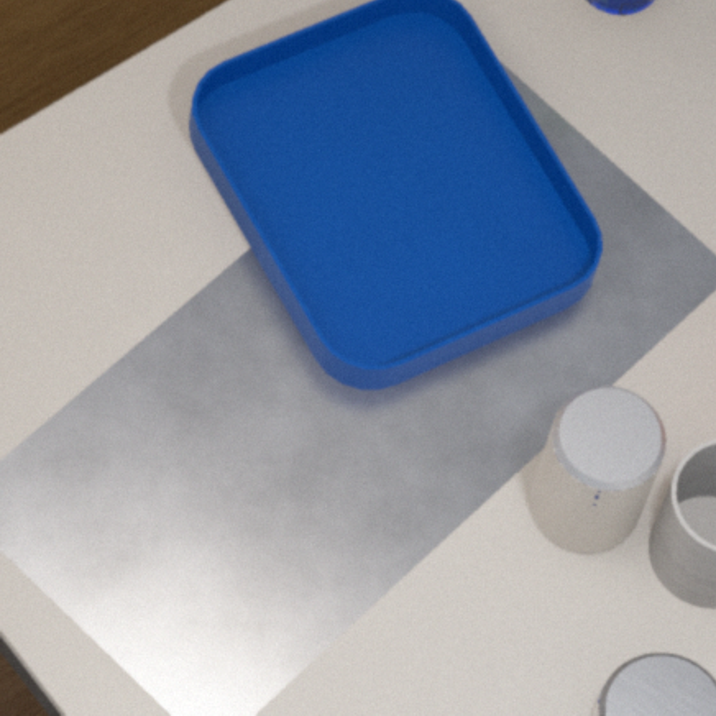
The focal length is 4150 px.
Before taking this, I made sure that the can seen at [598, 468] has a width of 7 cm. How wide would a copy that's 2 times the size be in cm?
That would be 14 cm.

